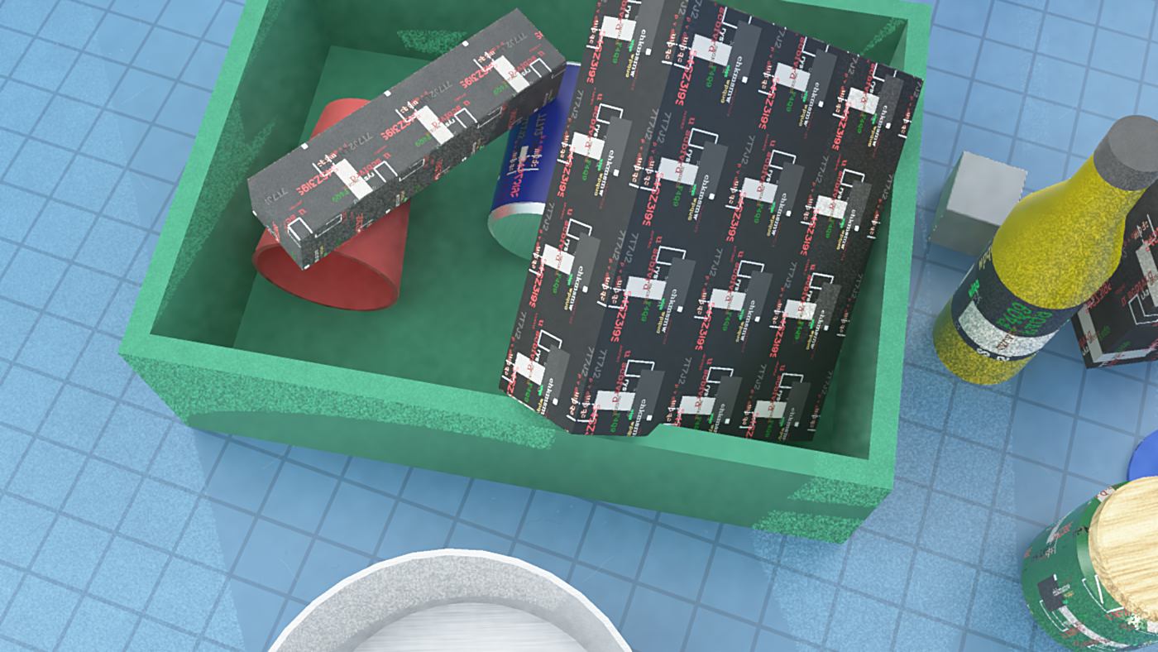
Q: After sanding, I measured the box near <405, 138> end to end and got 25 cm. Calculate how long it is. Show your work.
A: True size = 25.0 cm (your figure)
Answer: 25.0 cm
